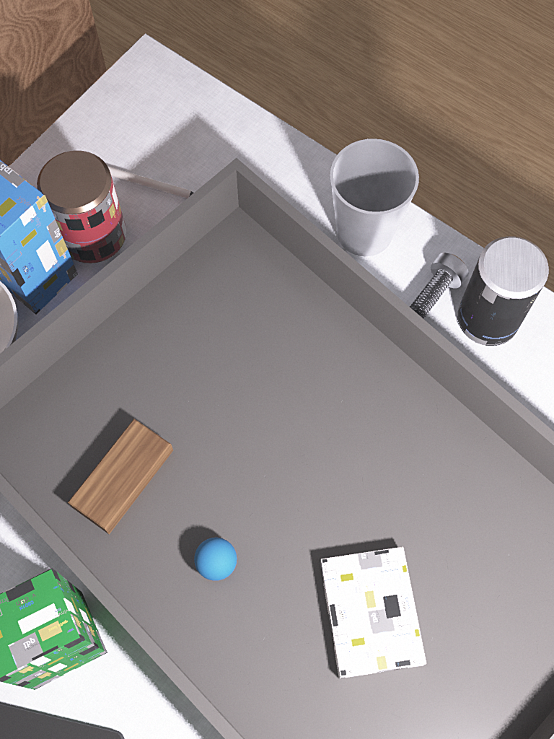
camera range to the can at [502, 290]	881 mm.
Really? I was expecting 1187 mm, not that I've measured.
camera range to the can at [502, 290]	881 mm.
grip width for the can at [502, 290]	63 mm.
